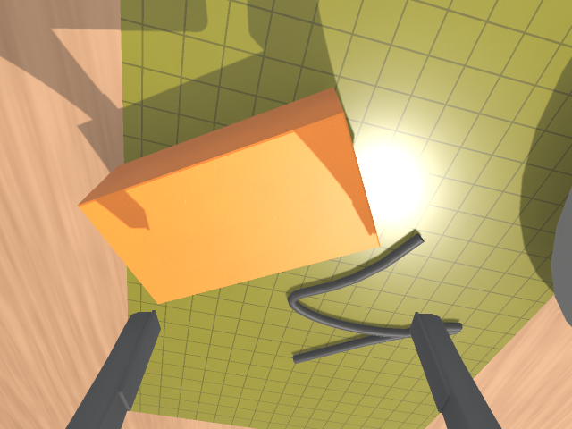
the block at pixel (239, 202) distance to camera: 115 millimeters
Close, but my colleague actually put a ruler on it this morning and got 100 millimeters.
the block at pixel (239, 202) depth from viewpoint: 100 millimeters
